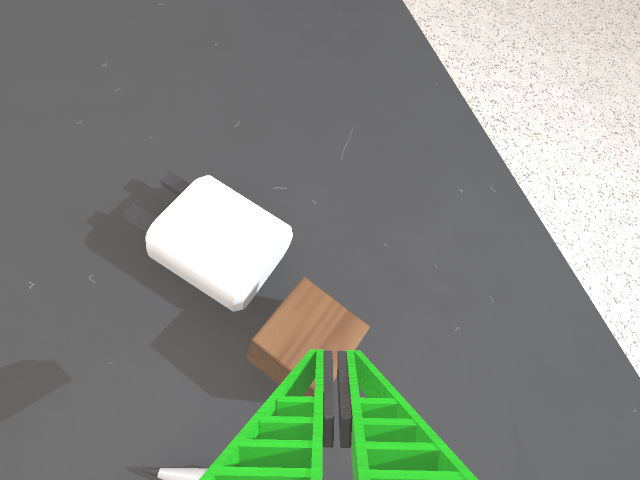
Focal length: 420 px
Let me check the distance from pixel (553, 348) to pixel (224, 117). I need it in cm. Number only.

20.7

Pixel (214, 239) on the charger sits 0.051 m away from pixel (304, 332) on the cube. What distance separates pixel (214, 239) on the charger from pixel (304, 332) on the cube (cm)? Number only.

5.1

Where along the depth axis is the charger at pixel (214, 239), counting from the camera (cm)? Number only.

16.4

